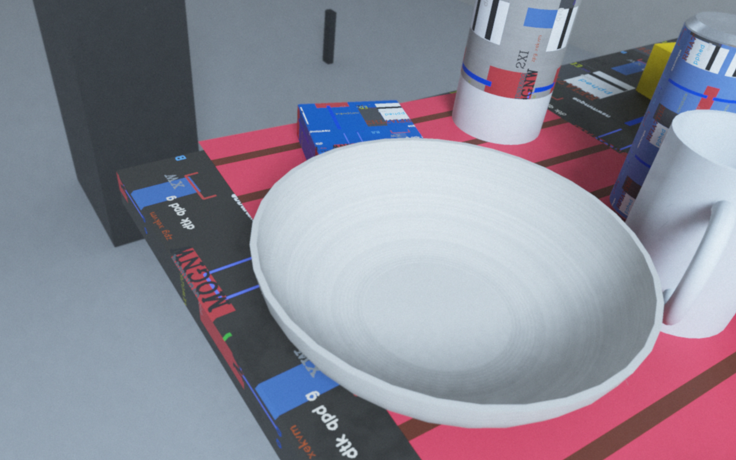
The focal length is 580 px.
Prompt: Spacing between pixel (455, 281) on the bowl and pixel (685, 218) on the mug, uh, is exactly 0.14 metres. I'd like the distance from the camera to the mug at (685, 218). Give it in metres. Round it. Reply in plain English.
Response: The depth is 0.33 metres.

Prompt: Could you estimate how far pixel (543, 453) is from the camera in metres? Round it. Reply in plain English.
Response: It's 0.3 metres away.

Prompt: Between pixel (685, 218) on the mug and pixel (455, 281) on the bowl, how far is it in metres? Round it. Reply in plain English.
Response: Based on your figure, 0.14 metres.

